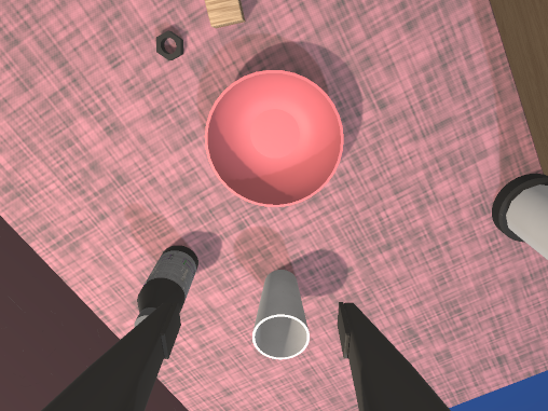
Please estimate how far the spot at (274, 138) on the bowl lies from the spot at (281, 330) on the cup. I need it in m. 0.245 metres
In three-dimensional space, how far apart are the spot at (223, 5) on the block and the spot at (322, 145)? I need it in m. 0.177 metres
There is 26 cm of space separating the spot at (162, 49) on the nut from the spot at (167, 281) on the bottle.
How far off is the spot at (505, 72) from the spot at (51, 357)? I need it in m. 0.785 metres
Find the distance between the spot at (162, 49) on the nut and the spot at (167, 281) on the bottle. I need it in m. 0.26 metres
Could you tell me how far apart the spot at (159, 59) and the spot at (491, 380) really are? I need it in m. 0.693 metres
